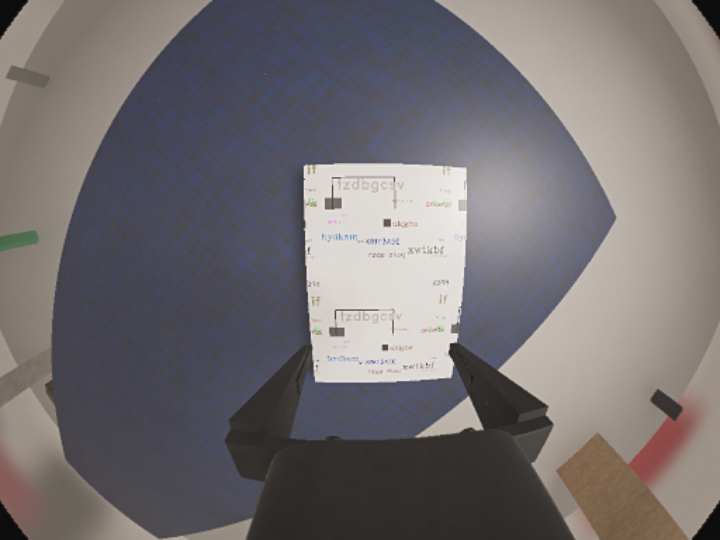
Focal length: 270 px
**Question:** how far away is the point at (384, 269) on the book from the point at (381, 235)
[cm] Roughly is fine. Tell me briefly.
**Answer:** Roughly 3 cm in a straight line.

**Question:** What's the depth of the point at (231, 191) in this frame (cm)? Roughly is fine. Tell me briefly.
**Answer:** About 22 cm from the camera.

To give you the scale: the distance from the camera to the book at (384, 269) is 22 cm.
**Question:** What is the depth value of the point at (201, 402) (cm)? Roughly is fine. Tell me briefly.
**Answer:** That's 27 cm.

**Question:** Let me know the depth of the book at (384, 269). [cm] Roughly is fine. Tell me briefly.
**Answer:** The answer is 22 cm.

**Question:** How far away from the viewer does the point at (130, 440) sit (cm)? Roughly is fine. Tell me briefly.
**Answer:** The depth is 31 cm.

